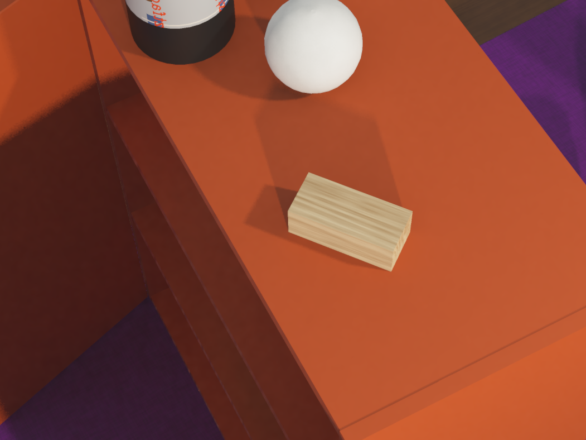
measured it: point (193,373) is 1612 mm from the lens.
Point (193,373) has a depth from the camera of 1612 mm.
